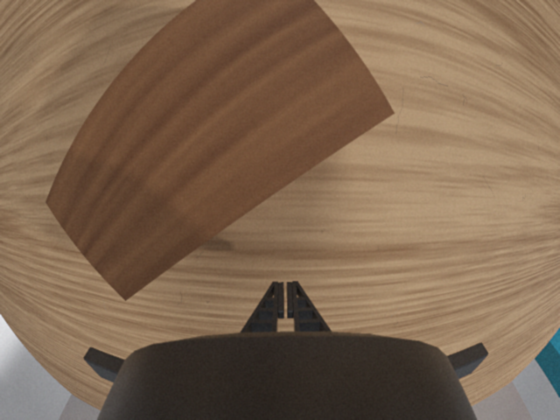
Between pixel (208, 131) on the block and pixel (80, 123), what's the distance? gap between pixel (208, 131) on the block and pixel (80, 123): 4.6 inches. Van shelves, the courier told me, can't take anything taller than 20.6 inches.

4.6 inches.

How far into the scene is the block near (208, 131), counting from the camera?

About 2 inches.

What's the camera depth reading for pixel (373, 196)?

About 4.4 inches.

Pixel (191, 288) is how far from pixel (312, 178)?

About 4 inches.

